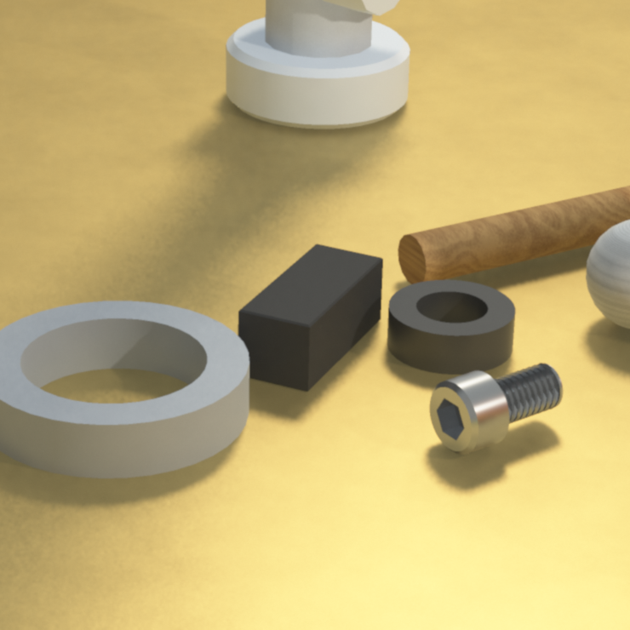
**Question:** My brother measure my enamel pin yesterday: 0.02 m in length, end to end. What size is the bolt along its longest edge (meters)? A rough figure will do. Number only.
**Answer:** 0.06

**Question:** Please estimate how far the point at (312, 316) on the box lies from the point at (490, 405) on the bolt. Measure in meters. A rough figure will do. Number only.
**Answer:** 0.1

